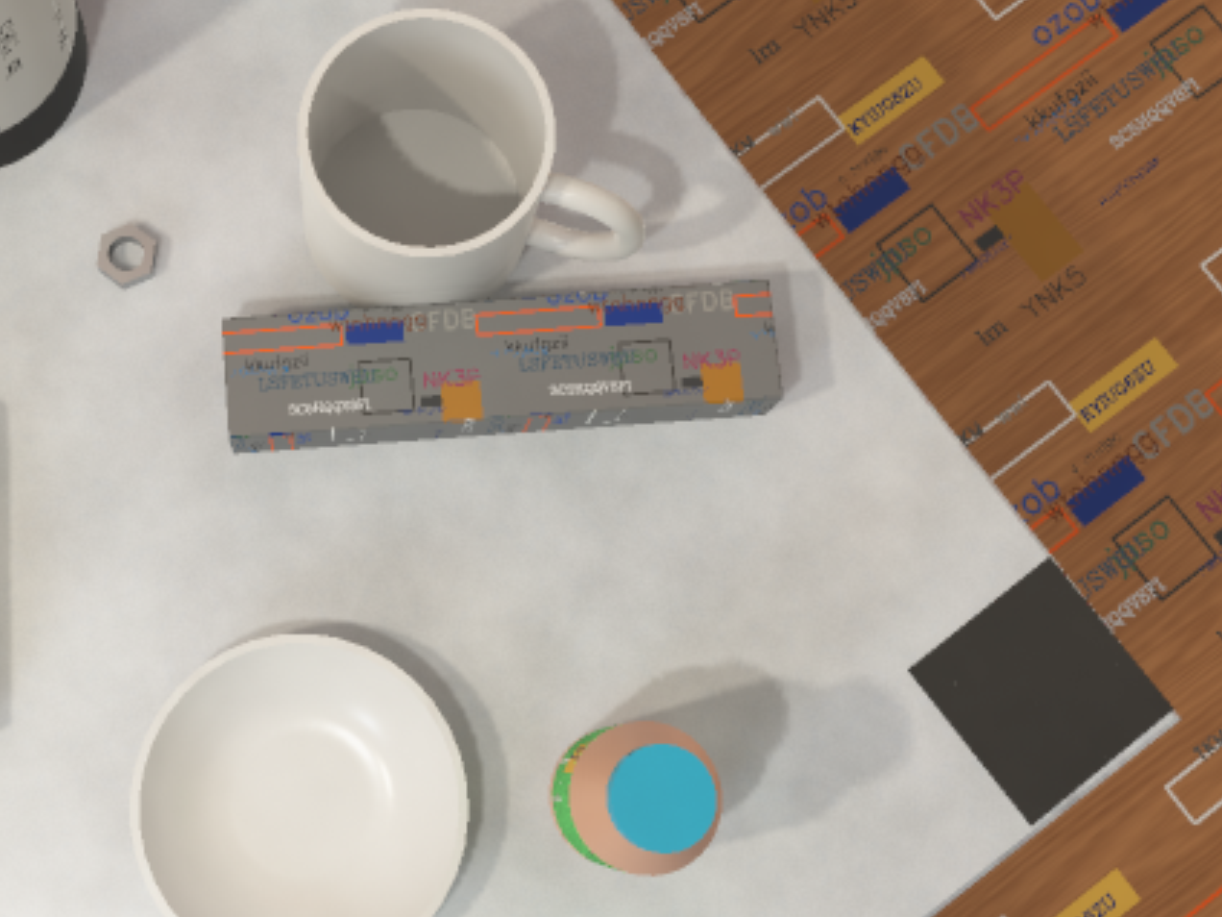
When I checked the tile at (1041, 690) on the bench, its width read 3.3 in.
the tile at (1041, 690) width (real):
3.3 in.
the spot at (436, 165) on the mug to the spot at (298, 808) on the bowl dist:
11.9 in.
